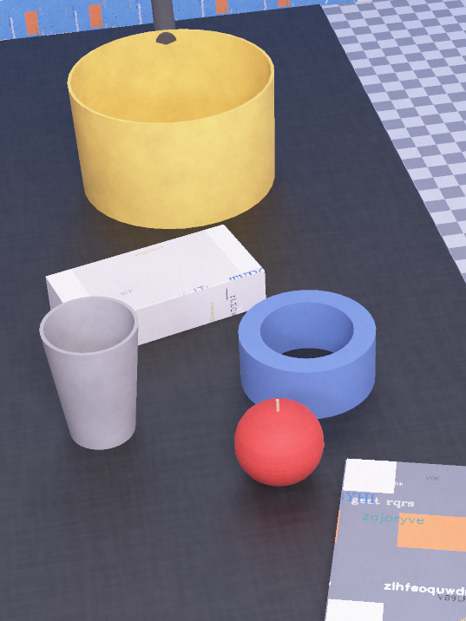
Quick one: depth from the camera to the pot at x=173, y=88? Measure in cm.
151.3
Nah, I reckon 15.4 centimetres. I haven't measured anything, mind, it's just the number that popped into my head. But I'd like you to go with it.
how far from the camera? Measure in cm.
151.3
